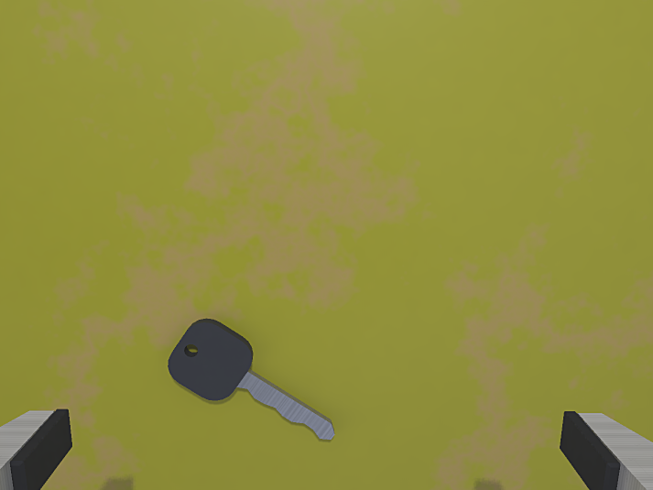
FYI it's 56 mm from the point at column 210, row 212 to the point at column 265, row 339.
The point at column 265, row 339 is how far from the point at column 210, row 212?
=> 56 mm
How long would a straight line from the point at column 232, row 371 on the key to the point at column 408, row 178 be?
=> 104 mm
